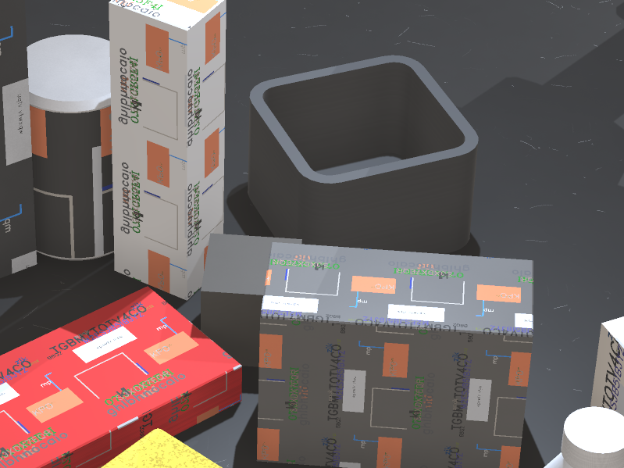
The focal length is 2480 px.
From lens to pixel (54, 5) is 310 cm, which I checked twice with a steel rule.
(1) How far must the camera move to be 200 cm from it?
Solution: 110 cm
